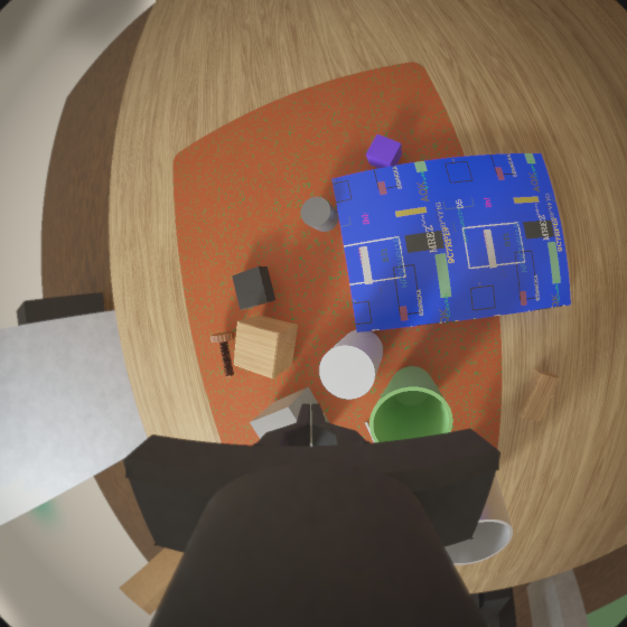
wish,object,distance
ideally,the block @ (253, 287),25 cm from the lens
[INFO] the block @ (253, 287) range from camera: 28.2 cm.
